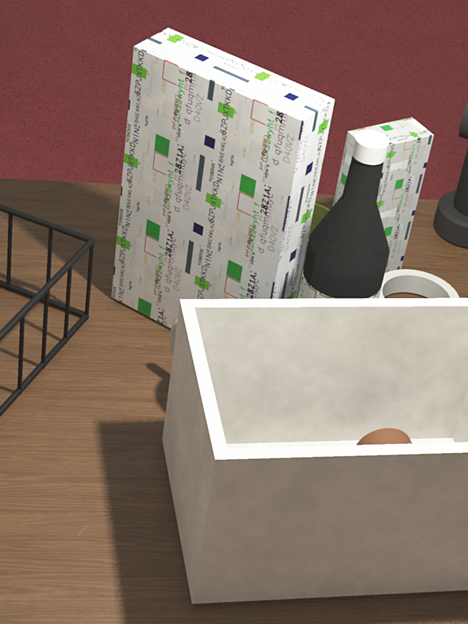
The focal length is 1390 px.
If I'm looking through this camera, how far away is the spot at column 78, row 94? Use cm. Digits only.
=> 330.2
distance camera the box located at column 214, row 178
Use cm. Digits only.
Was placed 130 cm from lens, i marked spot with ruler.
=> 130
